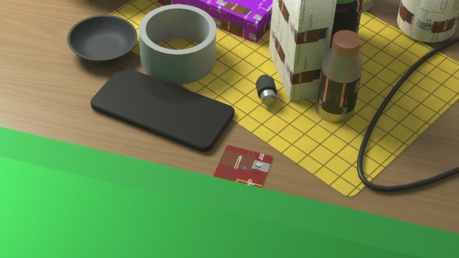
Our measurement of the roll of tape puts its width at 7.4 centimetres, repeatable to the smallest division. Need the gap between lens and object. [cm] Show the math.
Physical span ~ 7.4 cm (your figure)
Edge pixels: (140, 44), (216, 44)
Apparent span = 216 - 140 = 76 px
Focal length ~ 860 px
Distance from the camera = focal length * physical span / apparent span = 860 * 7.4 / 76 = 83.7 cm
